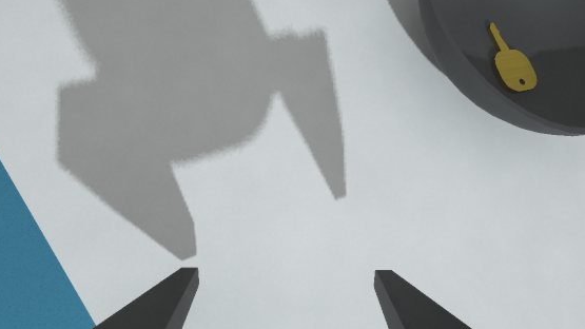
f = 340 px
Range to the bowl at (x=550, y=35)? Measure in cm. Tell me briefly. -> Relative to the camera, the bowl at (x=550, y=35) sits at a depth of 21.1 cm.
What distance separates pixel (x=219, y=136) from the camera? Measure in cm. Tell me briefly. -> The z-distance from the camera to pixel (x=219, y=136) is 14.6 cm.
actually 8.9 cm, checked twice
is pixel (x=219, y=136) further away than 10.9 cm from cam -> no
